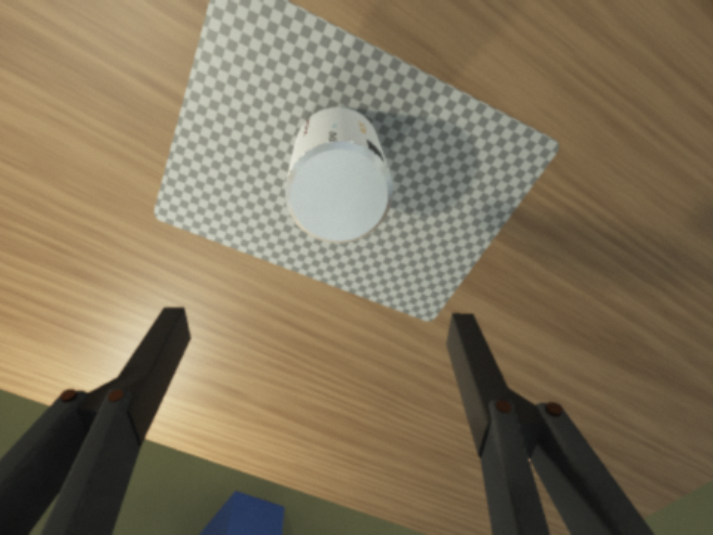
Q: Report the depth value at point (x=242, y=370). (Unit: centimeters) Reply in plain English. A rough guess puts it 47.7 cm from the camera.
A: I'd say 52.5 centimetres.
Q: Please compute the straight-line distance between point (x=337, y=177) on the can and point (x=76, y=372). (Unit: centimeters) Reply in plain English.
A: It comes to 44.1 centimetres.
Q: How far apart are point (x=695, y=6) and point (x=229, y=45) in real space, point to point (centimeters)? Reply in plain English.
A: It comes to 35.8 centimetres.
